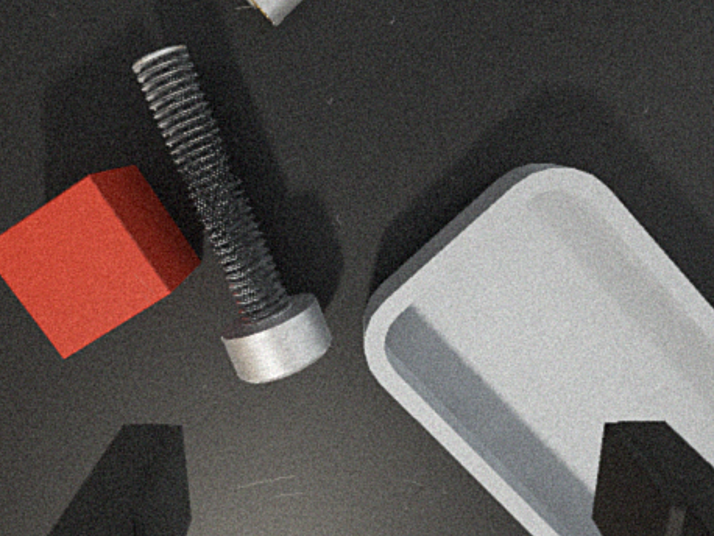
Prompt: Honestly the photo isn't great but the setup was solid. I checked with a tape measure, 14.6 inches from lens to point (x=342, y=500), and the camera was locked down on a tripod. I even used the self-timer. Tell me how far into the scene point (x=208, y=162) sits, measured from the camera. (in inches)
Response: 11.5 inches

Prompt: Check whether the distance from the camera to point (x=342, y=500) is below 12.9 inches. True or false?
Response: false

